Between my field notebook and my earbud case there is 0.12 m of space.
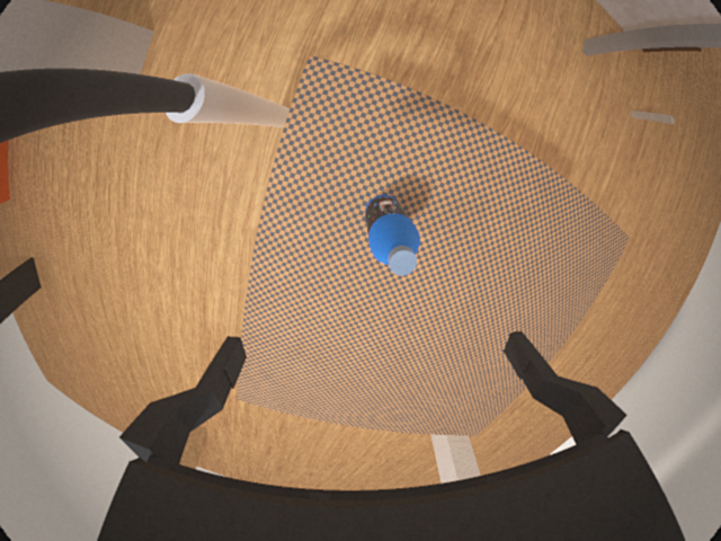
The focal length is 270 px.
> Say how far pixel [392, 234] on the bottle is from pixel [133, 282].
About 1.923 m, straight-line.
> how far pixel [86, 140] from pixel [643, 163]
Around 3.716 m, point to point.
